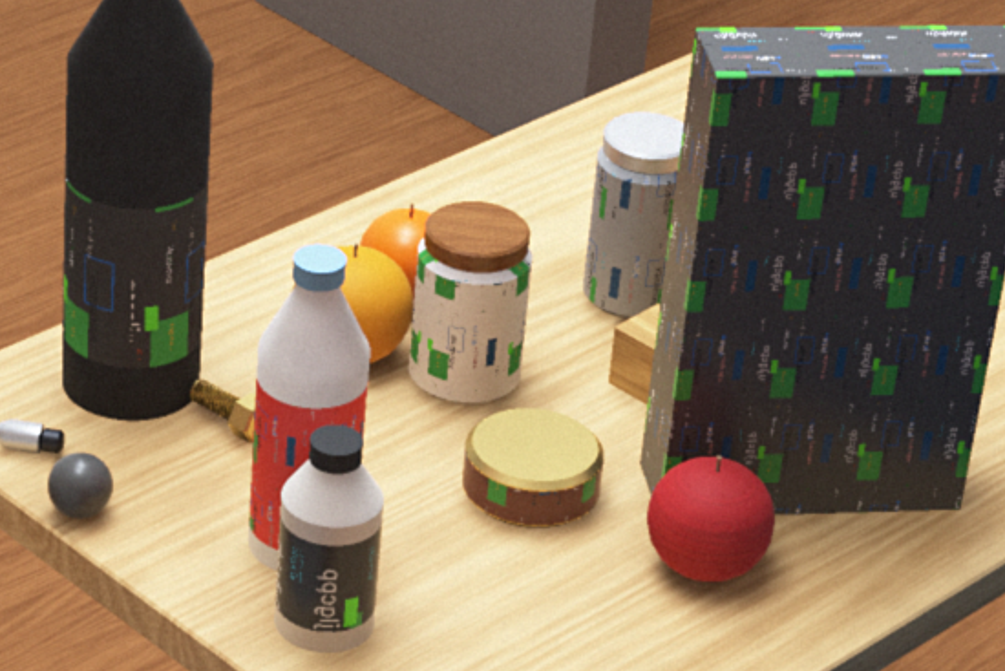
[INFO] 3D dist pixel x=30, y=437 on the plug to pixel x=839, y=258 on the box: 0.5 metres.
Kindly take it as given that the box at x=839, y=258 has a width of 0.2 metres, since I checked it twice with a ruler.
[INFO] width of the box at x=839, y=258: 0.2 metres.
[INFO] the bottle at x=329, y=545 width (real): 0.06 metres.
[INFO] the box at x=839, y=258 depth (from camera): 2 metres.
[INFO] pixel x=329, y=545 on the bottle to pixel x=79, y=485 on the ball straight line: 0.19 metres.
